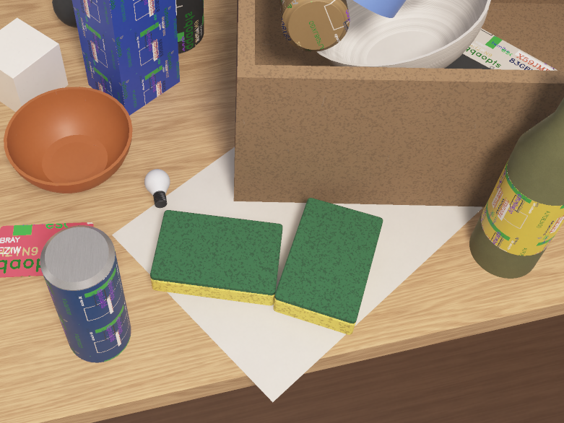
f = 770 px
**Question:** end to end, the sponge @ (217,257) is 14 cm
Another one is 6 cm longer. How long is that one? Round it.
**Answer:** 20 cm

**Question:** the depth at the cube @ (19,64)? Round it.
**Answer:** roughly 99 cm

